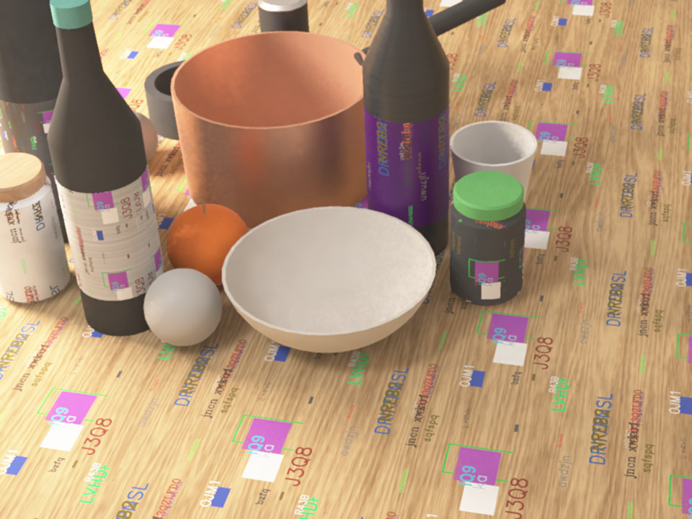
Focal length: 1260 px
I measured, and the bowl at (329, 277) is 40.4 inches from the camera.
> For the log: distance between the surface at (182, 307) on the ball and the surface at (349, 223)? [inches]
6.7 inches.
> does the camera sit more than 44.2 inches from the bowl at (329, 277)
Nope.
